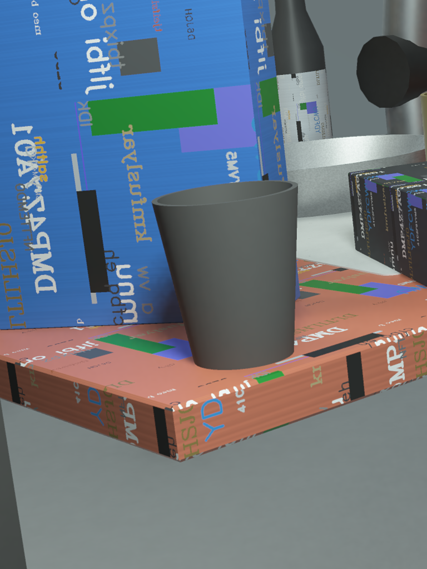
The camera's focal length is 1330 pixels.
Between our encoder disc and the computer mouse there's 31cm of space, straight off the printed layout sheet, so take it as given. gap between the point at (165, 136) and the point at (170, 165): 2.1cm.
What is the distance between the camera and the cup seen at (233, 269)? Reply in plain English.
Depth: 82.7cm.
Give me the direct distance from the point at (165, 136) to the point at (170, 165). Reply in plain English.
Straight line: 2.1cm.
